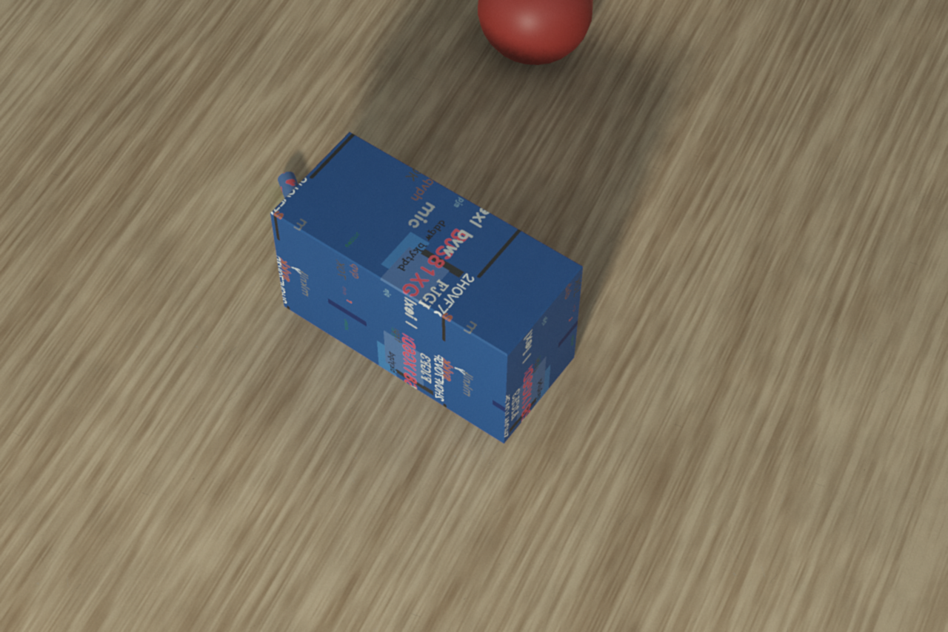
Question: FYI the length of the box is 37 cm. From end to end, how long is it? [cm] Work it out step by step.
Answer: Real span = 37.0 cm (from the question)
No estimate is needed, so the answer is 37.0 cm.
